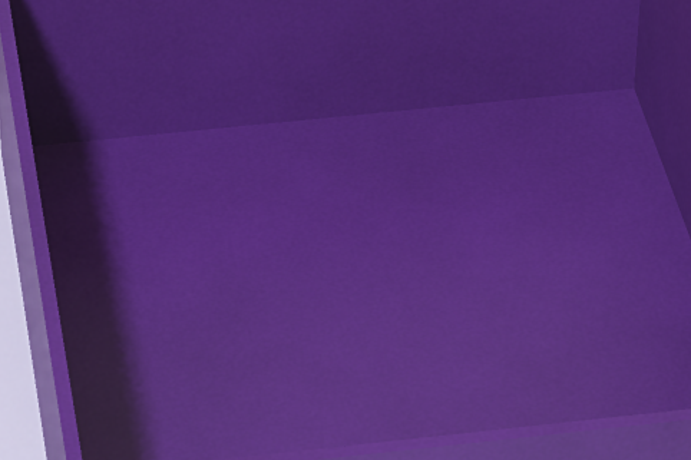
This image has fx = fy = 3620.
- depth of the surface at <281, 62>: 71.1 cm.
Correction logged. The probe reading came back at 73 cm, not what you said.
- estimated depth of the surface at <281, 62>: 73 cm.
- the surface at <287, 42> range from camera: 72.7 cm.
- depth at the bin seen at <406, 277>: 70.1 cm.
